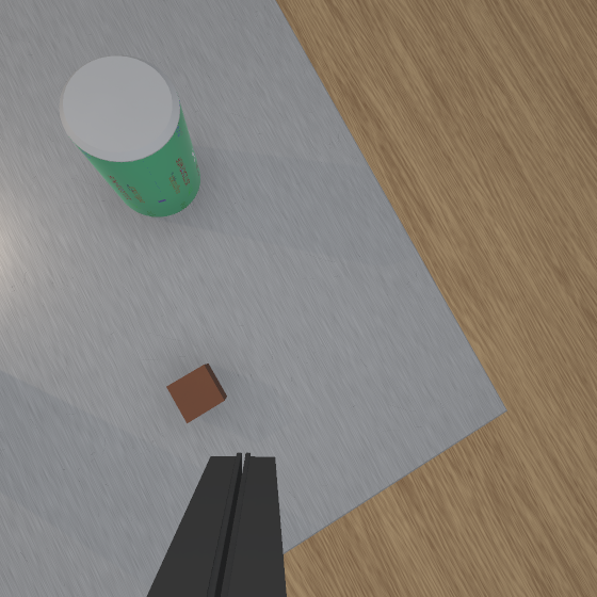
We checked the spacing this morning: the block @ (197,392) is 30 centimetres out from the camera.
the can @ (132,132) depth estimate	24.3 centimetres
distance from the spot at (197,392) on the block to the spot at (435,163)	107.7 centimetres
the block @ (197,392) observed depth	30 centimetres
